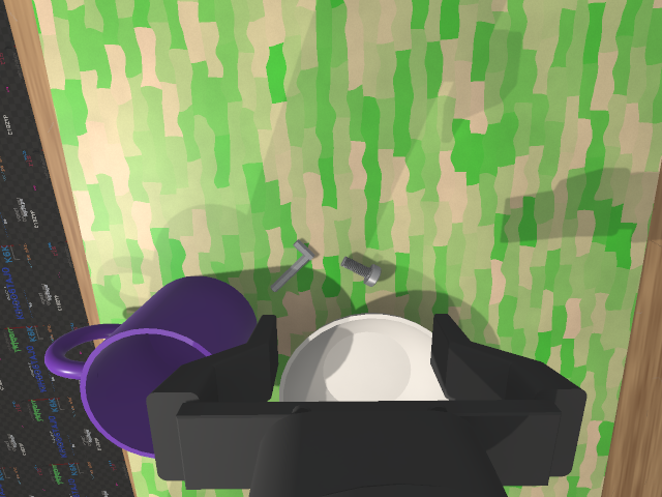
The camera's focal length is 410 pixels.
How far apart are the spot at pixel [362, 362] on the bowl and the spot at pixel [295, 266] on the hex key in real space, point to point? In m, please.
roughly 0.09 metres
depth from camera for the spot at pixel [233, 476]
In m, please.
roughly 0.106 metres
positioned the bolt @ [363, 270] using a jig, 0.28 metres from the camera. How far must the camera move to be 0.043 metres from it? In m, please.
0.237 metres
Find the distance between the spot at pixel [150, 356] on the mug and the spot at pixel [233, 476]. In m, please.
roughly 0.216 metres
